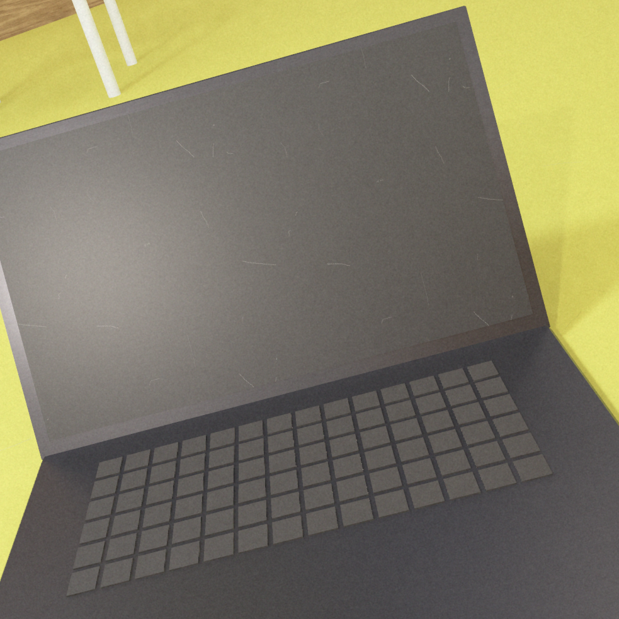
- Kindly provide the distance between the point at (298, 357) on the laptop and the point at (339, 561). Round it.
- 17 cm.
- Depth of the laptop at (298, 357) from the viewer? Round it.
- 53 cm.
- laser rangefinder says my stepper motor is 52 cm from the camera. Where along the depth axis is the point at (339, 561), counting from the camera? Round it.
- 39 cm.
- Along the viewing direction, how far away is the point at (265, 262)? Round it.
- 53 cm.
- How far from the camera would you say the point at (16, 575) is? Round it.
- 44 cm.
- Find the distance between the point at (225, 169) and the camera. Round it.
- 53 cm.
